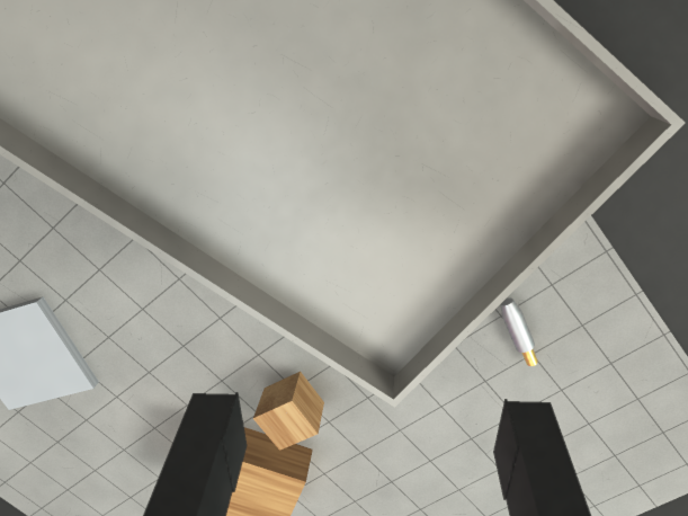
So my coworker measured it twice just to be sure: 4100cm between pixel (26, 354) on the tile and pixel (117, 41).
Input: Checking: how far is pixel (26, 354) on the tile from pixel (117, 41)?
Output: 4100cm can't be right. It looks like about 16.6cm.
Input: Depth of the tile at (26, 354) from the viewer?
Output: The depth is 27.3cm.
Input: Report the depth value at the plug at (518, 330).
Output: About 23.4cm from the camera.
